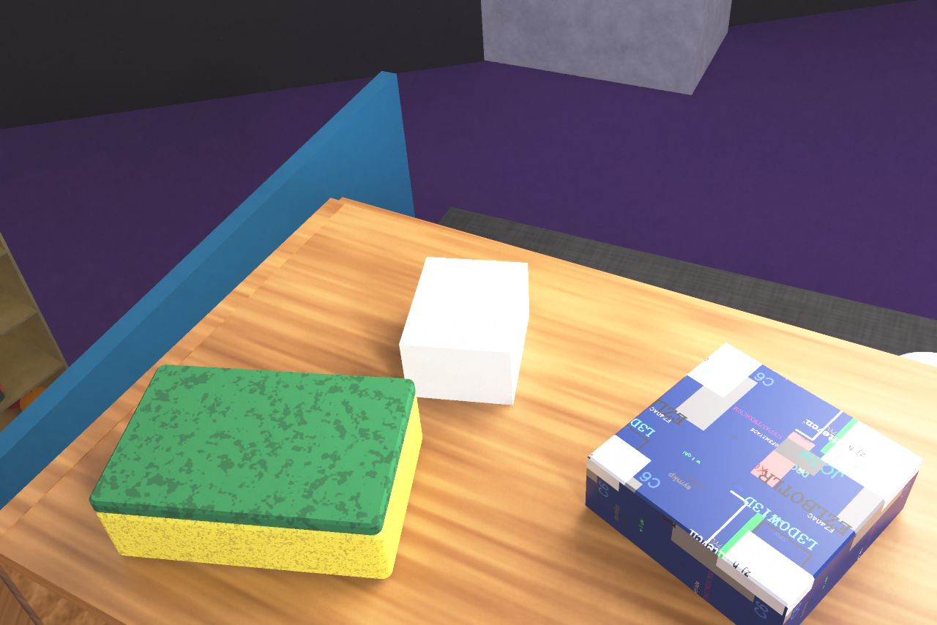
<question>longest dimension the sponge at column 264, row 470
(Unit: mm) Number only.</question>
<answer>102</answer>
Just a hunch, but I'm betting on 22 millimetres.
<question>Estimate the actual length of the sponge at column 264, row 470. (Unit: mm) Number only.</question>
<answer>102</answer>
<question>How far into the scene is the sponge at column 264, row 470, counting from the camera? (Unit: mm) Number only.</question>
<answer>308</answer>
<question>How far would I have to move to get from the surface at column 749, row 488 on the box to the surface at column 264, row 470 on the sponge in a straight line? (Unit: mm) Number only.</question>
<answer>156</answer>
